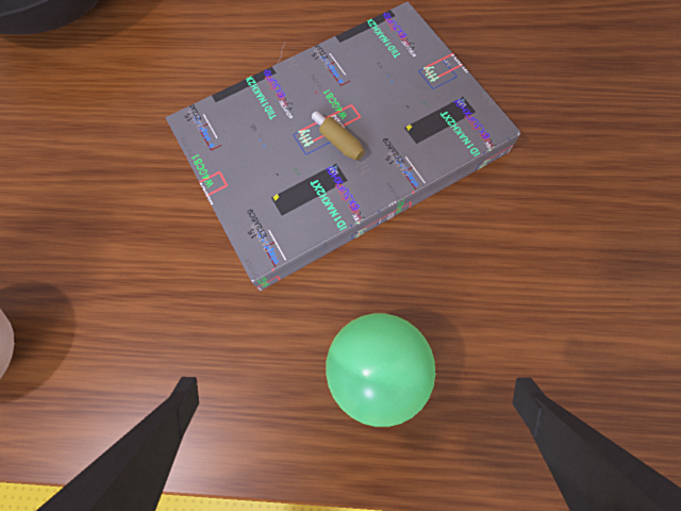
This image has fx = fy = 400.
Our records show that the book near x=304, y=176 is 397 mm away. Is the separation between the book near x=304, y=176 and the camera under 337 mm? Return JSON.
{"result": false}

